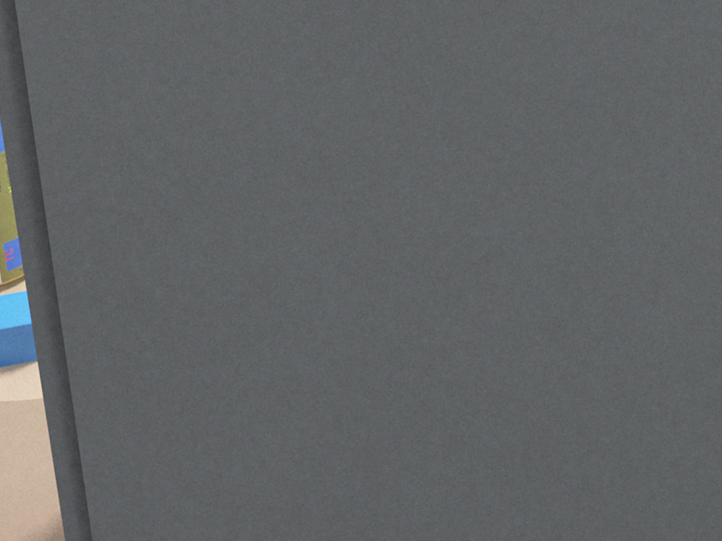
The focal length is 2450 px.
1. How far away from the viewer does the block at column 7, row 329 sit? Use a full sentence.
Measured from the camera, the block at column 7, row 329 is 38.9 in away.
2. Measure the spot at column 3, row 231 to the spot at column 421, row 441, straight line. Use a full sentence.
The straight-line distance between the spot at column 3, row 231 and the spot at column 421, row 441 is 23.3 in.
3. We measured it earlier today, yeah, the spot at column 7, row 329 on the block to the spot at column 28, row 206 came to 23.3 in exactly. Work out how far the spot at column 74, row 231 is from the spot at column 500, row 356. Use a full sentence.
The vector from the spot at column 74, row 231 to the spot at column 500, row 356 has a length of 3.3 in.
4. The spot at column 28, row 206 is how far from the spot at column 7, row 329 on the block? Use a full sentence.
The straight-line distance between the spot at column 7, row 329 on the block and the spot at column 28, row 206 is 23.3 in.
